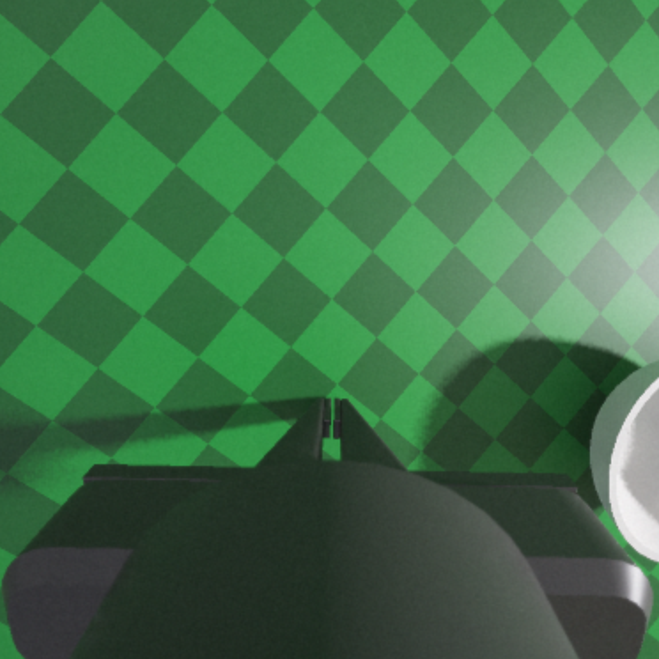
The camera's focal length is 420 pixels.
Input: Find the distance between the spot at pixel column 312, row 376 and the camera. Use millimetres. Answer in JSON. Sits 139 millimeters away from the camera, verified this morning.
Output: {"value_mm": 139}
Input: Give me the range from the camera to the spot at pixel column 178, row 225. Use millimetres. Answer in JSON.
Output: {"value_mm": 122}
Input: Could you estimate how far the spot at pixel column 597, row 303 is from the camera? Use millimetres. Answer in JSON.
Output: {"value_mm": 152}
